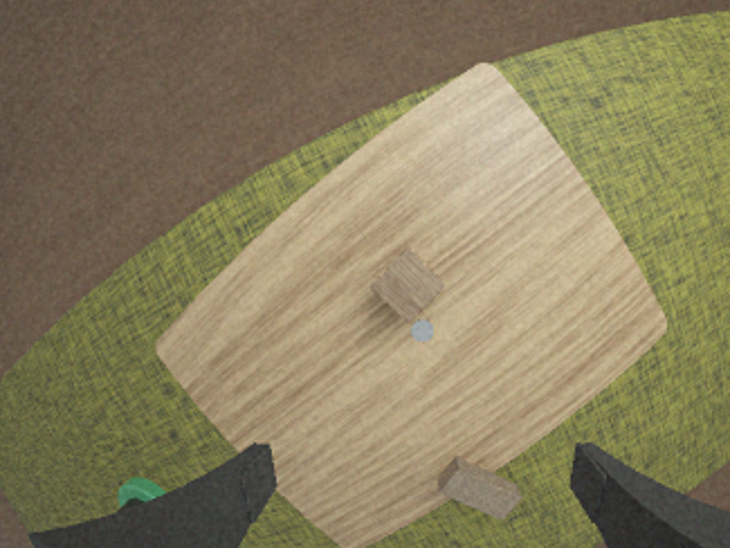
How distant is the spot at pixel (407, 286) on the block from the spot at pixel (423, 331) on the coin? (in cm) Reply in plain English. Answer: About 5.8 centimetres apart.
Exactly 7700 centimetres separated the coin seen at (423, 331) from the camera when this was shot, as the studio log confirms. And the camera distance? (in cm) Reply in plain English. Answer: Roughly 31.8 centimetres. The 7700 centimetres figure must have the wrong number or unit.
